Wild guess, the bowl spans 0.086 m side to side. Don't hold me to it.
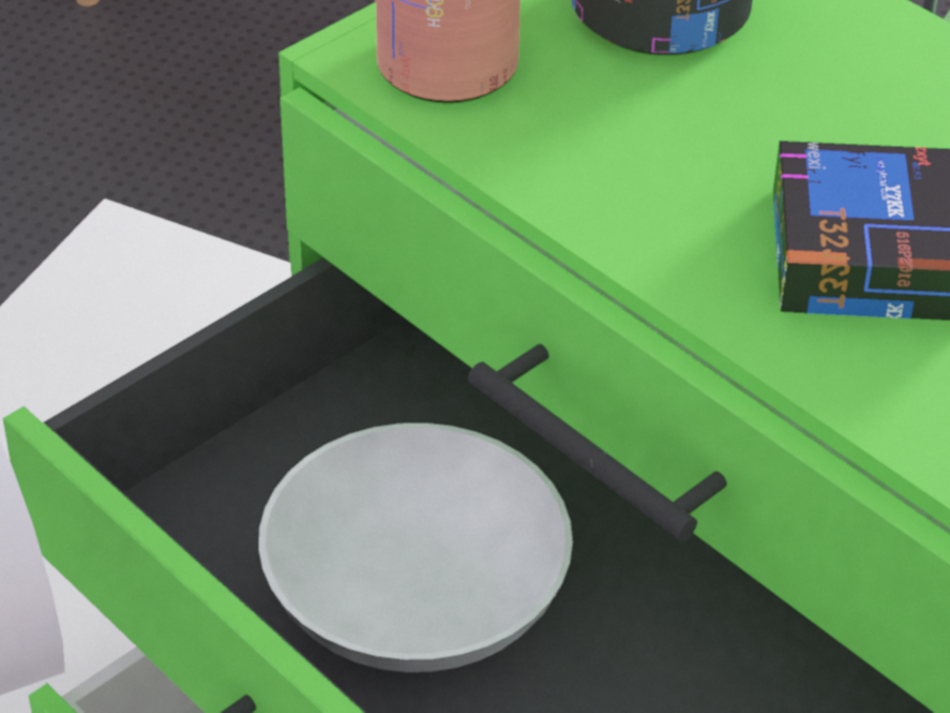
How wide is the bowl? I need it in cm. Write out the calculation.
Distance ~ 103.3 cm
Edges: (259, 547), (571, 547)
Apparent size = 571 - 259 = 312 px
Focal length ~ 2280 px
Physical size = distance * apparent size / focal length = 103.3 * 312 / 2280 = 14.1 cm
